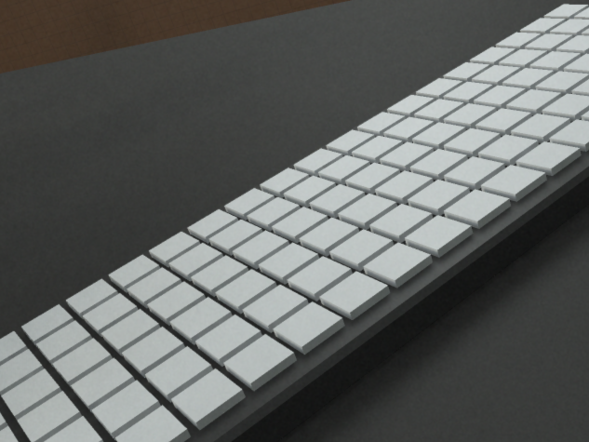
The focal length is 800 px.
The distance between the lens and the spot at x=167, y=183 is 43.1cm.
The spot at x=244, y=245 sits 30.4cm from the camera.
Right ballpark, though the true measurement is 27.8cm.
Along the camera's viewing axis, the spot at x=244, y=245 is 27.8cm out.
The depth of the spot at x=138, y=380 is 23.2cm.
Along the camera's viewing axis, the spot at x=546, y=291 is 23cm out.
